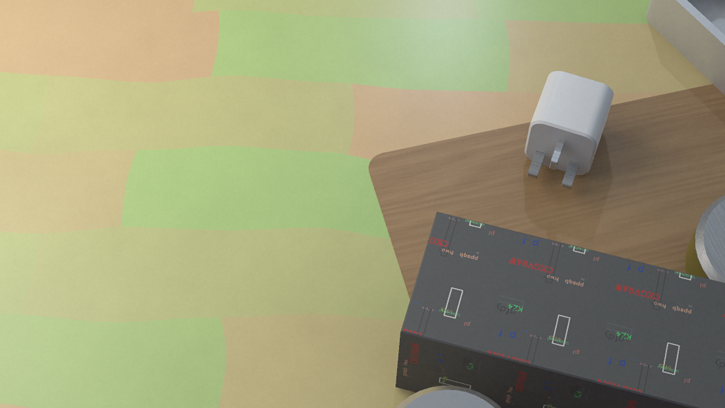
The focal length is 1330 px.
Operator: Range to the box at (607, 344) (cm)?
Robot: 69.8
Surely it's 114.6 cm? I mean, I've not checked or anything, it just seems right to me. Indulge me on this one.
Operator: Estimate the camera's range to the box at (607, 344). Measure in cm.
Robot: 69.8
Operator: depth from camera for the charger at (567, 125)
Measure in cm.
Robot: 80.7
